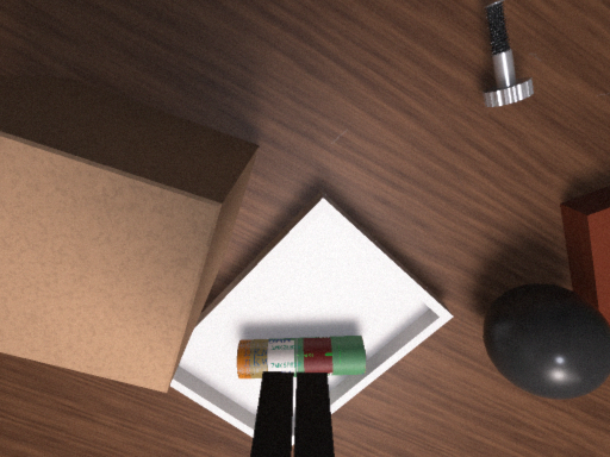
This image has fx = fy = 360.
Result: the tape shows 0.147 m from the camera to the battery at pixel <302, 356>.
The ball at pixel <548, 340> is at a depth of 0.122 m.
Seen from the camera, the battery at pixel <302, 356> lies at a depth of 0.147 m.
